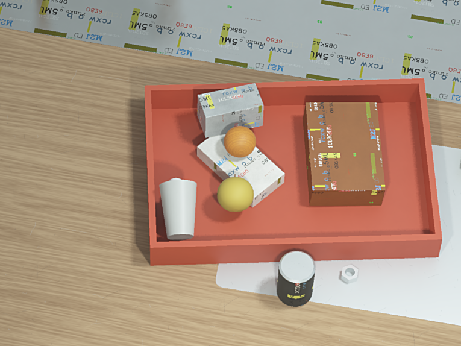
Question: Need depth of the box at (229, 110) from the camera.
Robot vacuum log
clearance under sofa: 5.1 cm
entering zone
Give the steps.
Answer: True span ≈ 8.0 cm
Opposite edges: (226, 89), (234, 126)
Span in pixels = sqrt((234 - 226)^2 + (126 - 89)^2) = 38 px
Focal length ≈ 2260 px
Distance = focal length * true span / span in pixels = 2260 * 8.0 / 38 = 475.8 cm
